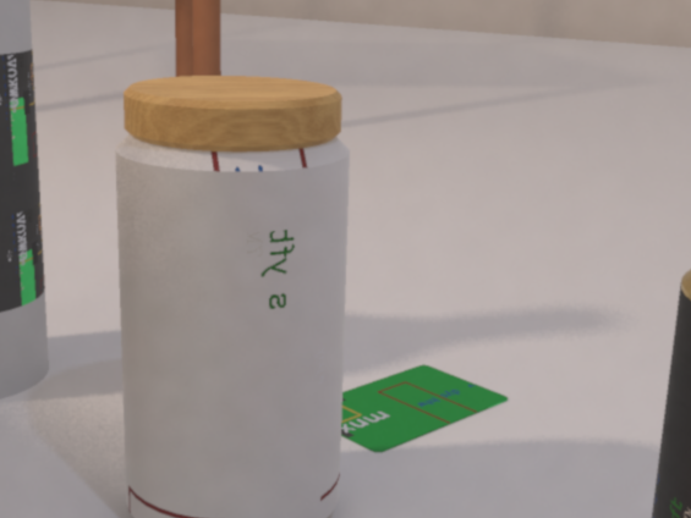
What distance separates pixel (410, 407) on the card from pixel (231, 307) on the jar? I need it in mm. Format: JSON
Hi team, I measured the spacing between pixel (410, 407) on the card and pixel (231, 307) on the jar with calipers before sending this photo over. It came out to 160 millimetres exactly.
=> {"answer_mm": 160}
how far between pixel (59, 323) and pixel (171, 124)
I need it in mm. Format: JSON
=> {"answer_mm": 266}
